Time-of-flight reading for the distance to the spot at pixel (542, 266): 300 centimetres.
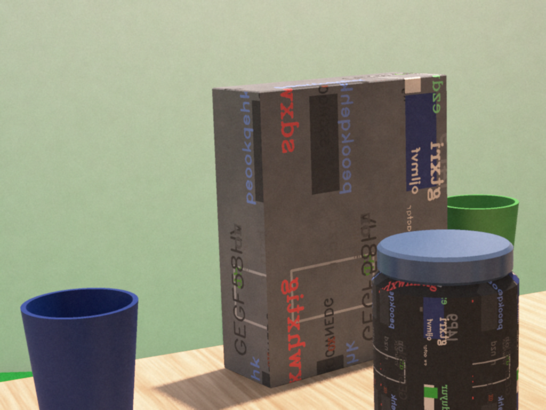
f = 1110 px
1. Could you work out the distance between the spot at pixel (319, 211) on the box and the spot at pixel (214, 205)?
232.1 centimetres
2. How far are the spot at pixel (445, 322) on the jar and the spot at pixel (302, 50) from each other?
244.9 centimetres
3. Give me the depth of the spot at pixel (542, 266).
300 centimetres
